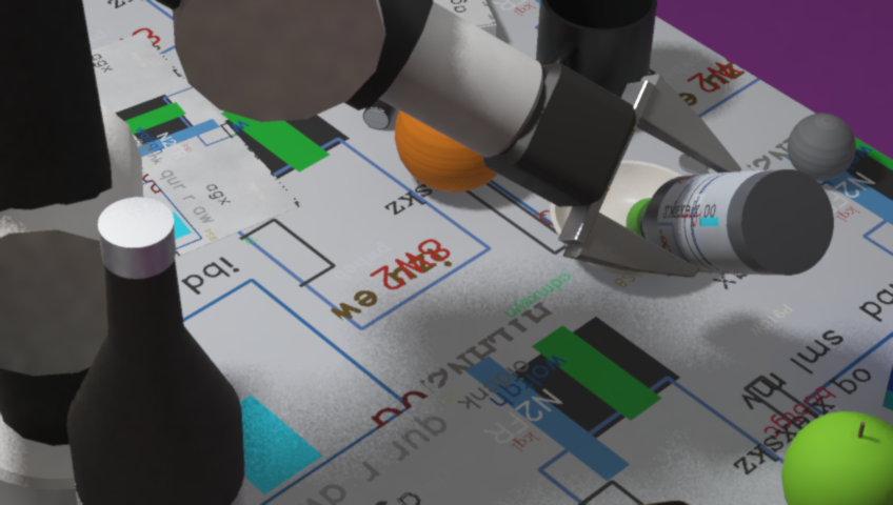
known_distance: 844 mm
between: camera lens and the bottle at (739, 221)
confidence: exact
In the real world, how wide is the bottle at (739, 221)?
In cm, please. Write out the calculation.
Depth = 84.4 cm (as stated)
Edges: (729, 173), (729, 273)
Size in pixels = 273 - 173 = 100 px
Focal length ≈ 2080 px
Actual size = depth · size in pixels / focal length = 84.4 · 100 / 2080 = 4.1 cm
